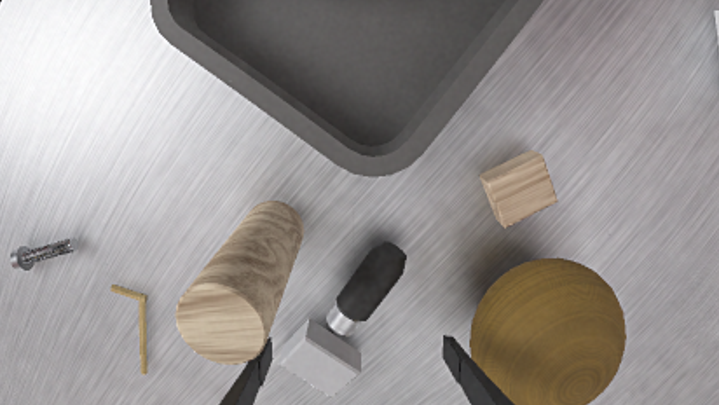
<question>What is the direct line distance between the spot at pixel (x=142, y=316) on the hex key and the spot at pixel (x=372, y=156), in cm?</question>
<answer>15.8 cm</answer>
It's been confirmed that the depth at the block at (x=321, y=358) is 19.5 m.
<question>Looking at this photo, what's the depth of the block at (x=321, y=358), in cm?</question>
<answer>19.5 m can't be right. It looks like about 19.5 cm.</answer>
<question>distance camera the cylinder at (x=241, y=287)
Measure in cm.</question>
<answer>11.4 cm</answer>
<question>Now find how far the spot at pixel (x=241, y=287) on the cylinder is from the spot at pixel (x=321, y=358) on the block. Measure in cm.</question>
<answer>9.7 cm</answer>
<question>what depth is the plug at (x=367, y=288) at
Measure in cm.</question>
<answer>18.5 cm</answer>
